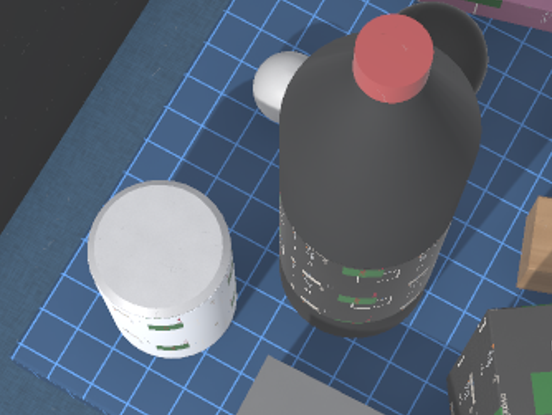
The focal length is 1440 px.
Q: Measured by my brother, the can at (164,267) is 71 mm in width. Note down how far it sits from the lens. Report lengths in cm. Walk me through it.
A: True span ~ 7.1 cm (your figure)
Opposite edges: (105, 299), (229, 236)
Span in the image = sqrt((229 - 105)**2 + (299 - 236)**2) = 139 px
Distance from the camera = focal length * true span / span in the image = 1440 * 7.1 / 139 = 73.6 cm
